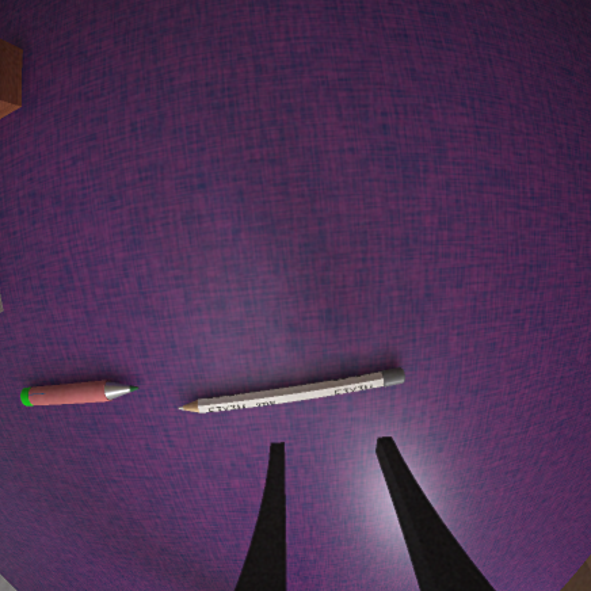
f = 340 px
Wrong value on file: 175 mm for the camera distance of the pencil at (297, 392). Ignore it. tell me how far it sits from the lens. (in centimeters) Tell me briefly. Roughly 15.8 centimeters.
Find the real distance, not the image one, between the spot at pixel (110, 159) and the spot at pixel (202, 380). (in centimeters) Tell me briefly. roughly 11.7 centimeters
